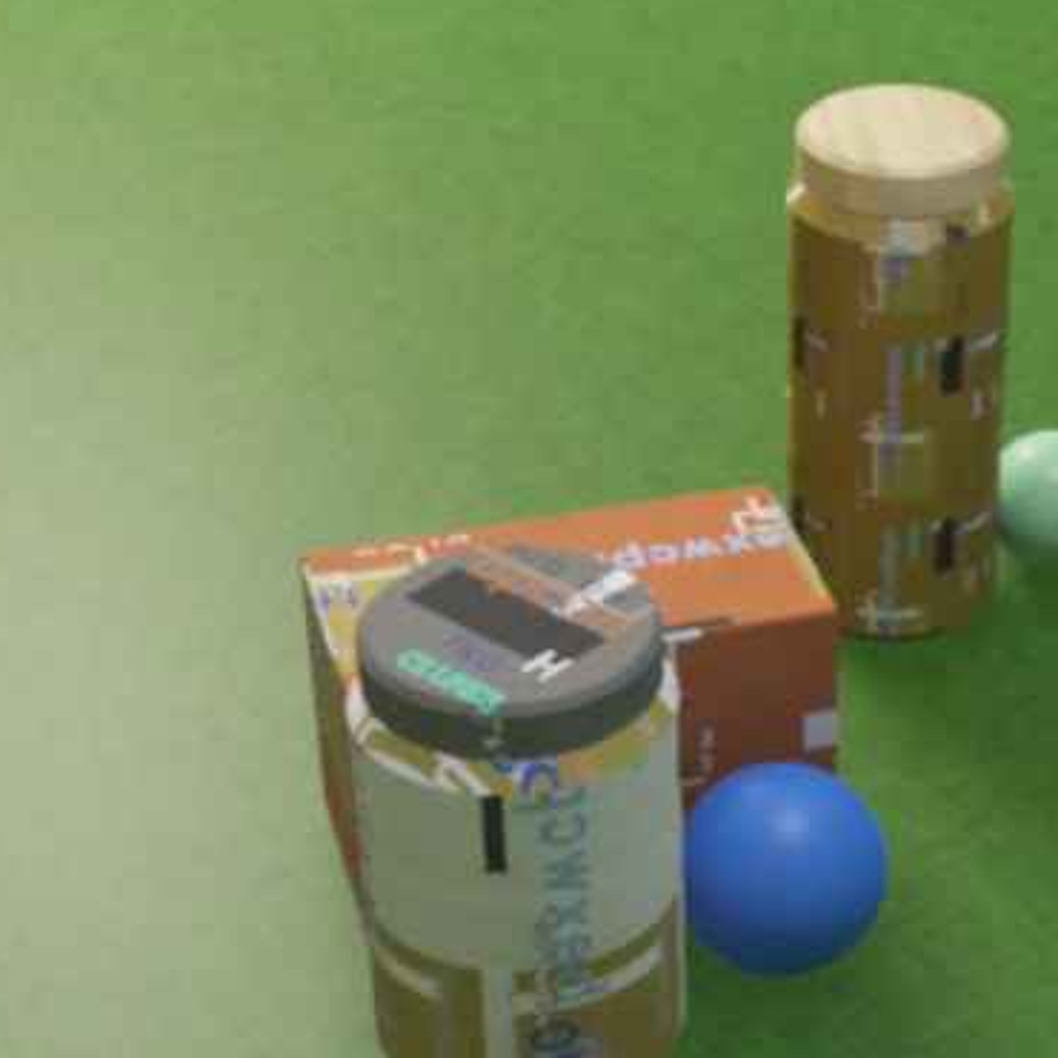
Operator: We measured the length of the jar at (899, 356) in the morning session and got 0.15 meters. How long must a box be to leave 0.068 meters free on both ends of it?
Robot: 0.286 meters
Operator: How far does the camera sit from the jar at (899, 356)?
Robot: around 0.801 meters
